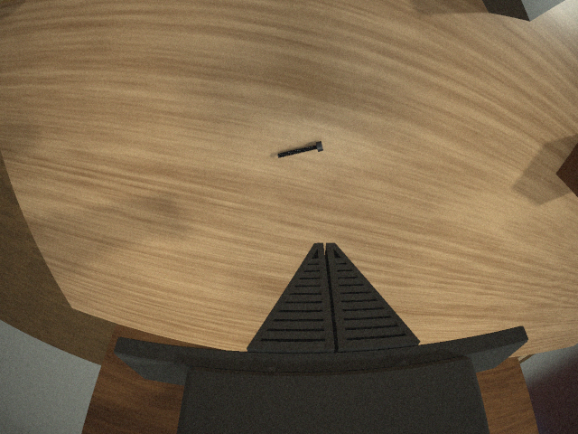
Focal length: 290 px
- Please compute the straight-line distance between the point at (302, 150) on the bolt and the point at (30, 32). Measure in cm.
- 19.6 cm
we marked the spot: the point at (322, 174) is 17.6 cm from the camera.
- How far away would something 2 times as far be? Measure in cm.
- 35.2 cm
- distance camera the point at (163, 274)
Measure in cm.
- 24.9 cm
